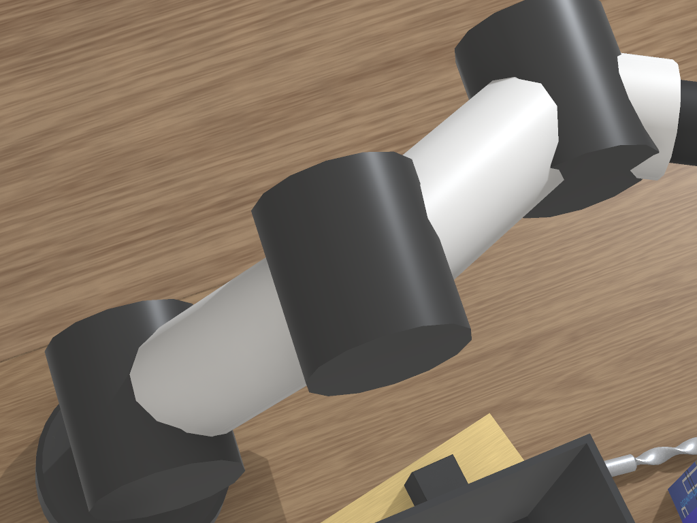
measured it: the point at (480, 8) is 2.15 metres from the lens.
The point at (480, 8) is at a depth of 2.15 metres.
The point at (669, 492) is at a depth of 1.26 metres.
